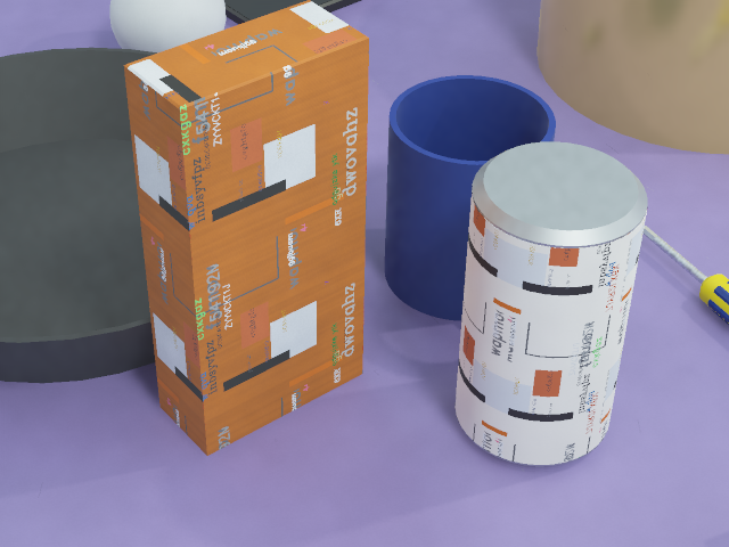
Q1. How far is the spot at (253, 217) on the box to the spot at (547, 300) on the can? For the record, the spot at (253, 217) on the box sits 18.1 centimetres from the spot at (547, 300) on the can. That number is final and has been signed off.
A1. From the spot at (253, 217) on the box to the spot at (547, 300) on the can it is 18.1 centimetres.

